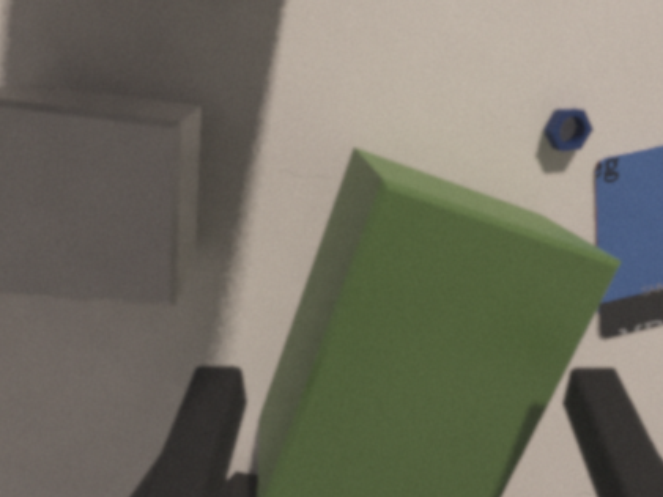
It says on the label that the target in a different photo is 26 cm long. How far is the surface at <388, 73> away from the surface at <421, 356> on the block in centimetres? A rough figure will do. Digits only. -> 7
